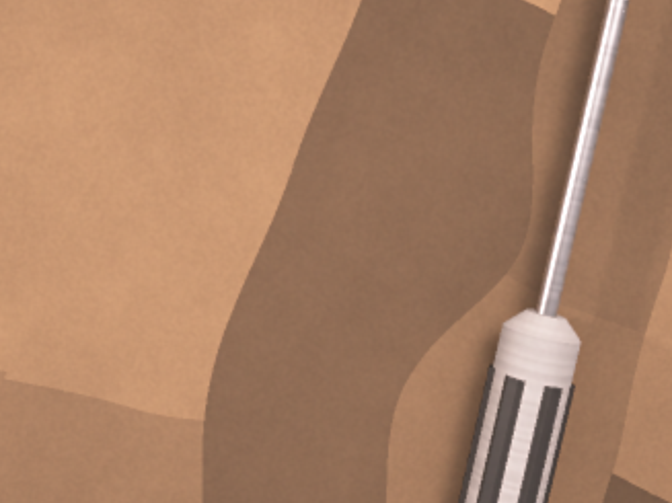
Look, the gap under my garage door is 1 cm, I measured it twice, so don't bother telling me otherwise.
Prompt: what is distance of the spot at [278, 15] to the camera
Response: Around 15.4 cm.

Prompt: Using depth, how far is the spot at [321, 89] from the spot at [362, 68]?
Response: I get 0.7 cm.

